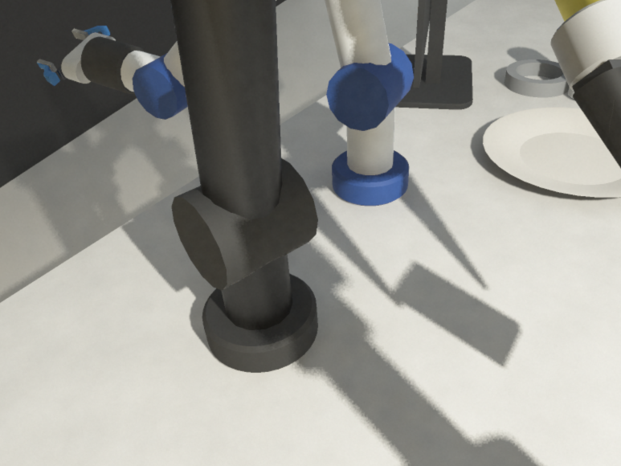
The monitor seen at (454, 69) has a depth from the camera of 0.989 m.
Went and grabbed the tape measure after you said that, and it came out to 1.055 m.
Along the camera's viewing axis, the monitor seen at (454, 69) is 1.055 m out.
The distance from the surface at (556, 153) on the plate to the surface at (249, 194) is 0.566 m.
